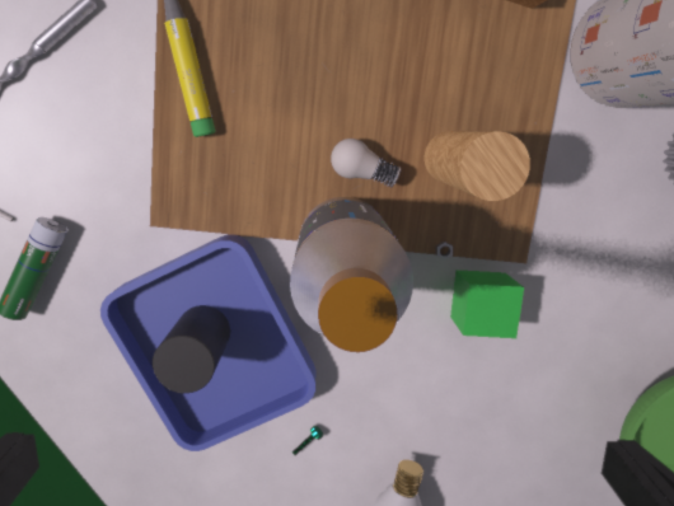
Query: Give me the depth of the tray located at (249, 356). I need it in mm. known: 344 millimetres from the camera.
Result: 344 millimetres
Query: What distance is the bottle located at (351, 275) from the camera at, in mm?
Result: 199 millimetres
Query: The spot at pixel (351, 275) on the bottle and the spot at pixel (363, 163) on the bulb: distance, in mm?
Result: 118 millimetres
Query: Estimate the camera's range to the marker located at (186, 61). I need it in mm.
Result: 292 millimetres
